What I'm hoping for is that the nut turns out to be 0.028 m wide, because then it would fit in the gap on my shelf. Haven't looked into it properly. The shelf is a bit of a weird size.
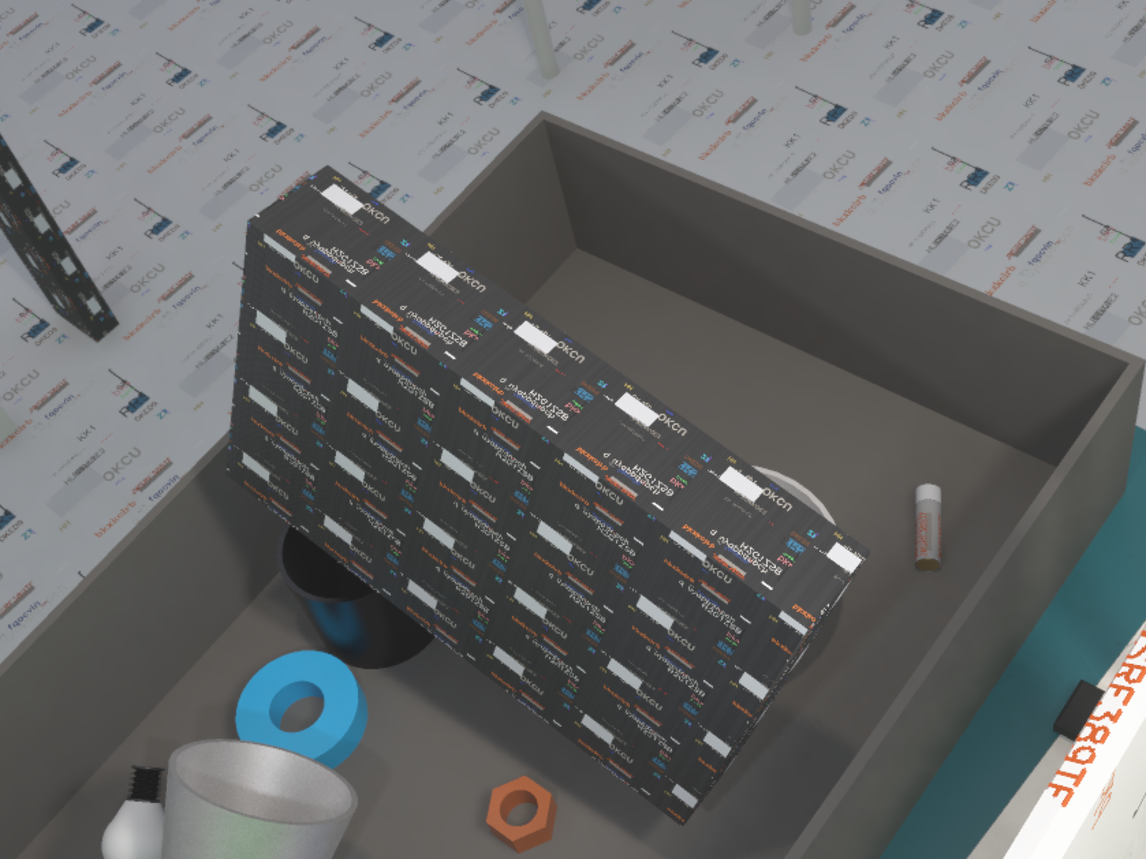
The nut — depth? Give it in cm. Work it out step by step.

True size: about 3.6 cm
Edge pixels: (489, 828), (553, 801)
Apparent size = sqrt((553 - 489)^2 + (828 - 801)^2) = 69 px
Focal length: about 1650 px
Depth = focal length * true size / apparent size = 1650 * 3.6 / 69 = 86.1 cm
